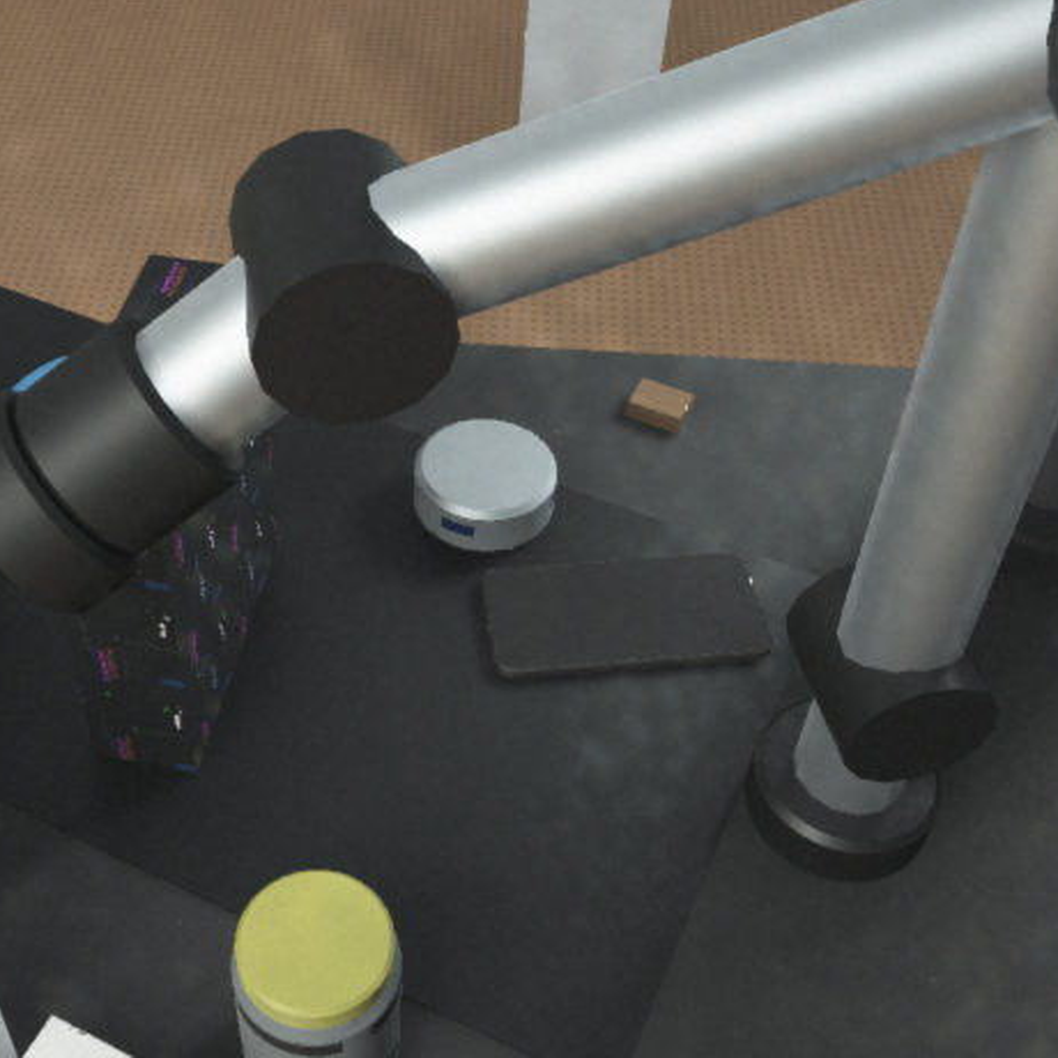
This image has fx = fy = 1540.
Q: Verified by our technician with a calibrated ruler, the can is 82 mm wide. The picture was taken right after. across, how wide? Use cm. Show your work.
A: Actual size: about 8.2 cm (from the question)
There's nothing to calculate: the width is 8.2 cm.
